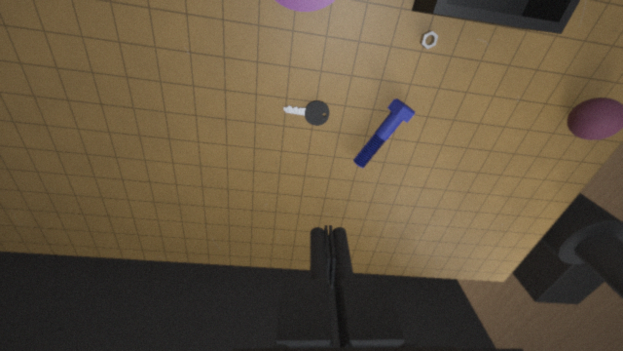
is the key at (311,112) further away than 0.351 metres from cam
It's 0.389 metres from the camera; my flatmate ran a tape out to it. Yes
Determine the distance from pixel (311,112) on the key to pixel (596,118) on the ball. 0.387 metres
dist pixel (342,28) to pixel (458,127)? 0.233 metres
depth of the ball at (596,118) 0.364 metres
